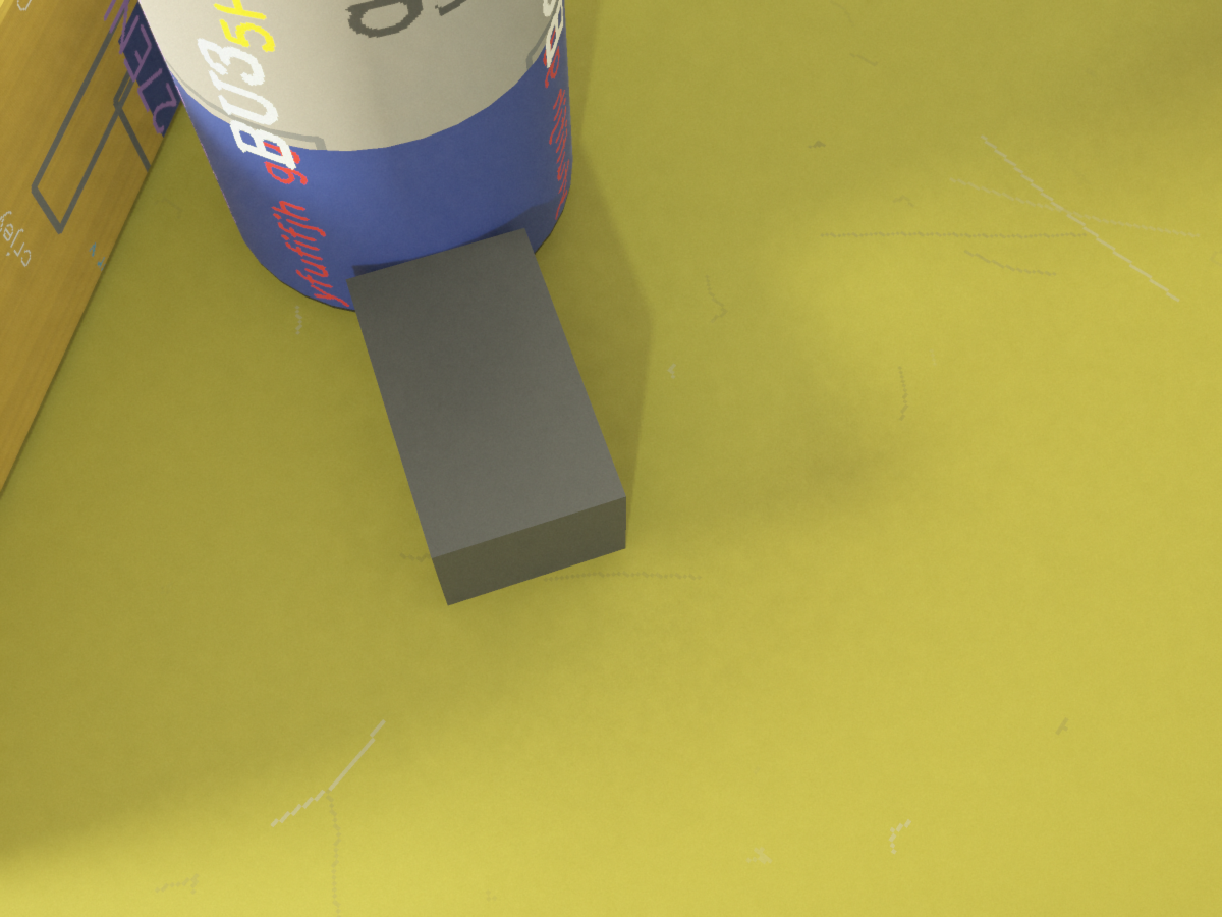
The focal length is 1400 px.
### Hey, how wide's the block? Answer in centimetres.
3.2cm.

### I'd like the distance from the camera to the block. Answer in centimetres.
22.6cm.

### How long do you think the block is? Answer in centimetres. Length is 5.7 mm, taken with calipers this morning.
It looks closer to 5.7cm, so I'd double-check that 5.7 mm.

